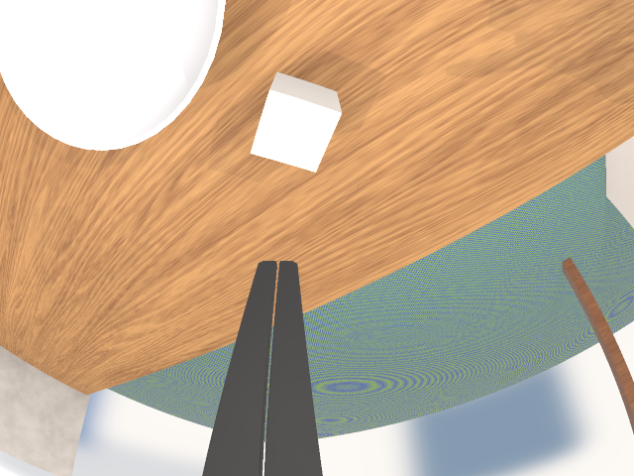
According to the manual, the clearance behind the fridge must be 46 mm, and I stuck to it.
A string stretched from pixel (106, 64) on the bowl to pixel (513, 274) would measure 2075 mm.
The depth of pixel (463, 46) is 148 mm.
